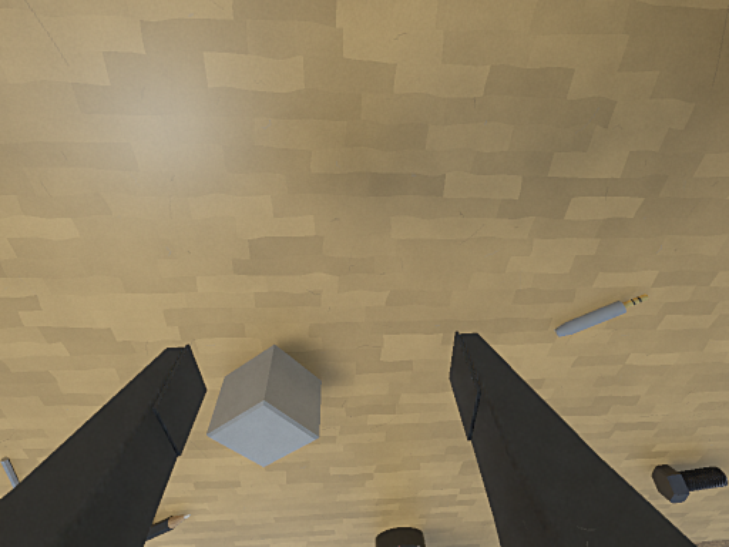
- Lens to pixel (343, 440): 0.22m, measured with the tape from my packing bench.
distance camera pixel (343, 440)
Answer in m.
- 0.22m
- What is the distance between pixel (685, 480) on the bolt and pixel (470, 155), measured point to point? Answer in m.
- Around 0.287m
